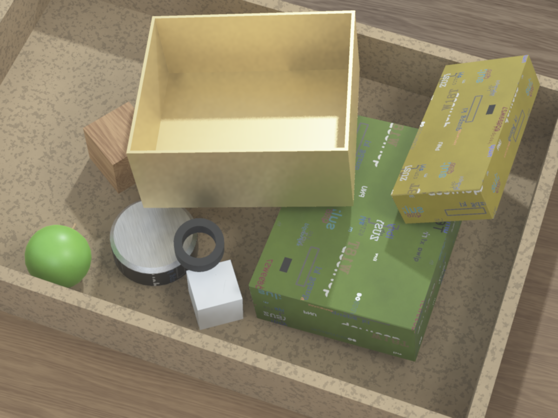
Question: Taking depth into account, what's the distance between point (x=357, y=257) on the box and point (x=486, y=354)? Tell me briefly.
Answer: Estimated: 14.6 cm.

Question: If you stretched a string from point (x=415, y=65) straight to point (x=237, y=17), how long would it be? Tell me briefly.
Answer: About 20.3 cm.

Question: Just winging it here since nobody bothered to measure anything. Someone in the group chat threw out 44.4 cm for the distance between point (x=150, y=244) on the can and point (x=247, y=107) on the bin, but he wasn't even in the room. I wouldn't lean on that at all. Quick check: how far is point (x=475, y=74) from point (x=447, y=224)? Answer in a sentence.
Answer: I get 16.5 cm.

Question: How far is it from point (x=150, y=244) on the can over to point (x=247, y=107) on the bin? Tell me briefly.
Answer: approx 17.1 cm

